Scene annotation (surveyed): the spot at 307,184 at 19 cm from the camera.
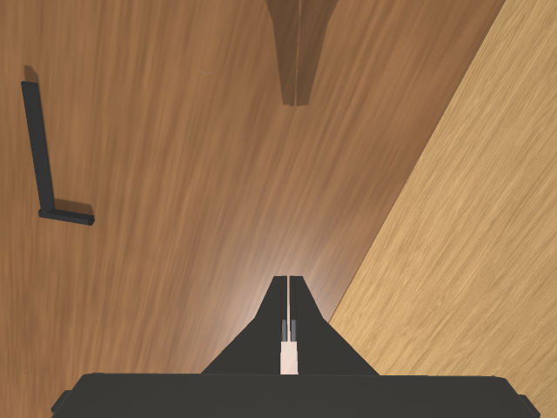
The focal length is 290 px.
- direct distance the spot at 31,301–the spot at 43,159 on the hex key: 13 cm
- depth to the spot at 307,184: 19 cm
